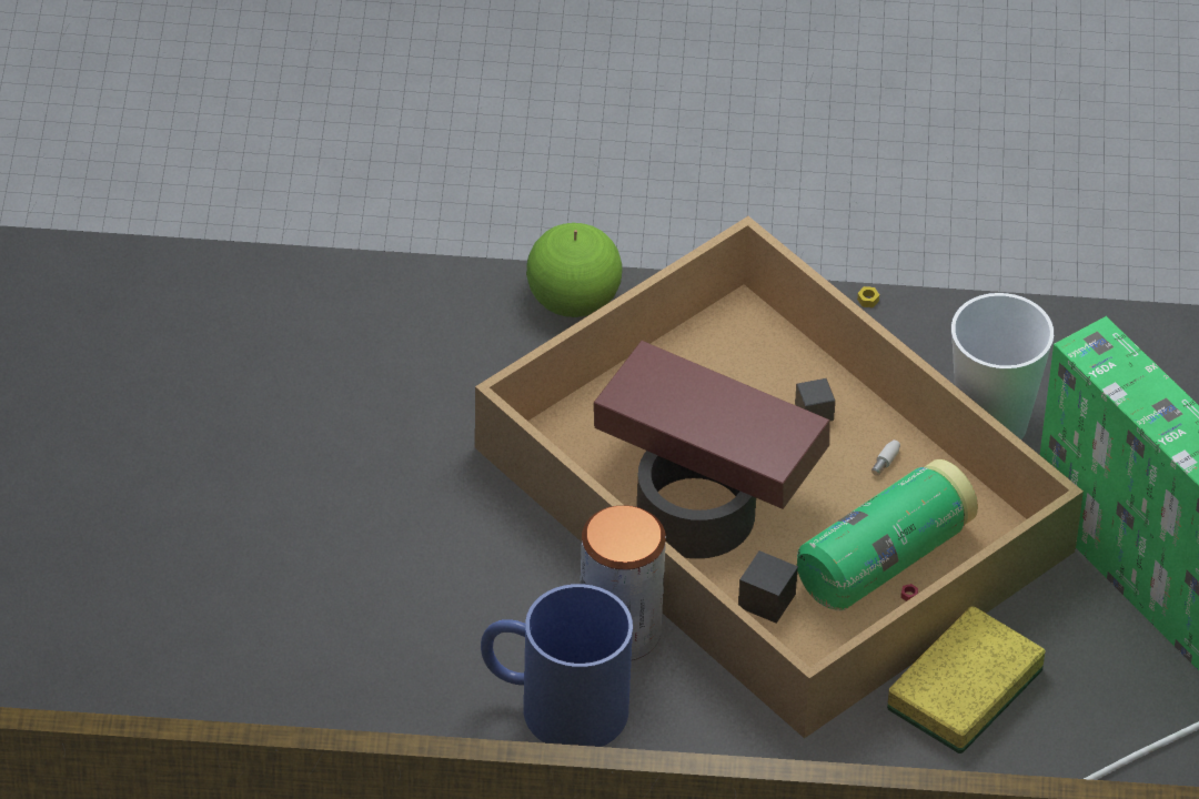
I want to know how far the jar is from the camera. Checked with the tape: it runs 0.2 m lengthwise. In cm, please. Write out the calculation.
Actual size = 20.0 cm (your figure)
Edges: (806, 589), (968, 480)
Size in the image = √((968 - 806)² + (589 - 480)²) = 195 px
Focal length ≈ 5640 px
Depth = focal length · actual size / size in the image = 5640 · 20.0 / 195 = 578.5 cm
